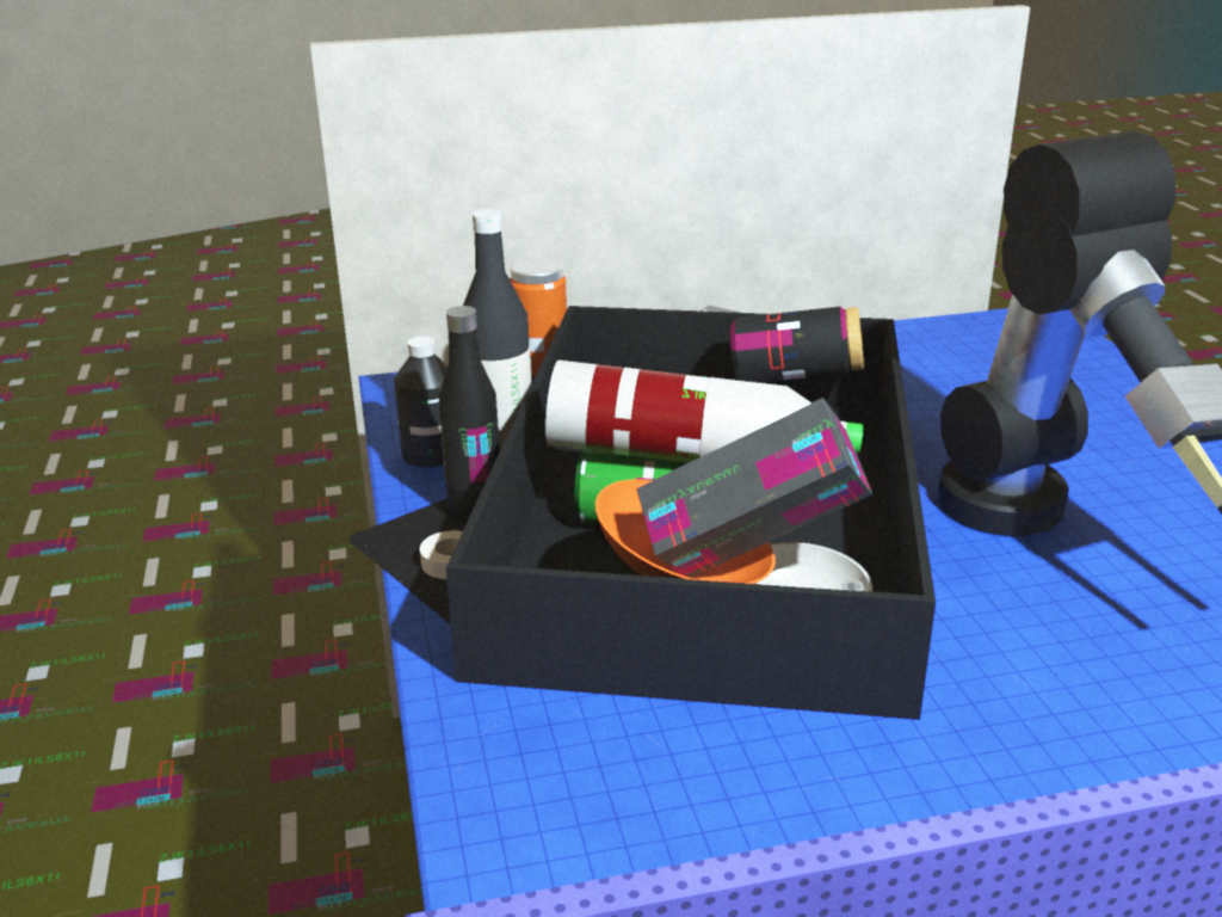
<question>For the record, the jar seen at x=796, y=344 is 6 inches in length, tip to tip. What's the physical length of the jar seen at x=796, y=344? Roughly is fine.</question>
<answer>6 inches.</answer>
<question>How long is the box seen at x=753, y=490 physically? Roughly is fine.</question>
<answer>Around 8 inches.</answer>
